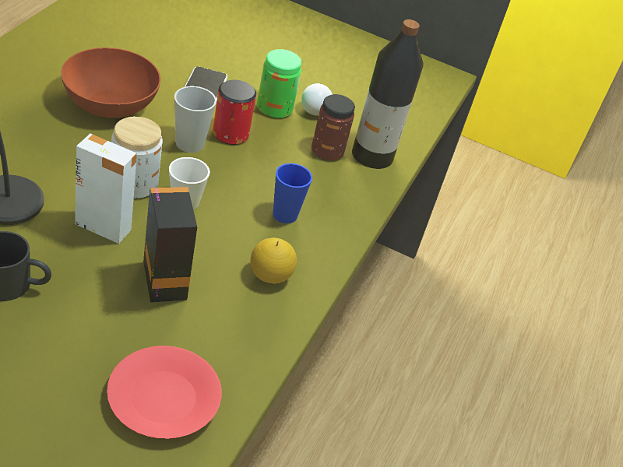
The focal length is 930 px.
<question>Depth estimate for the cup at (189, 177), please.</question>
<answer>I'd estimate 1.7 metres.</answer>
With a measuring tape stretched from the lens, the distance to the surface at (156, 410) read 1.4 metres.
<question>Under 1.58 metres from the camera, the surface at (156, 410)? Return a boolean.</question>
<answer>True</answer>
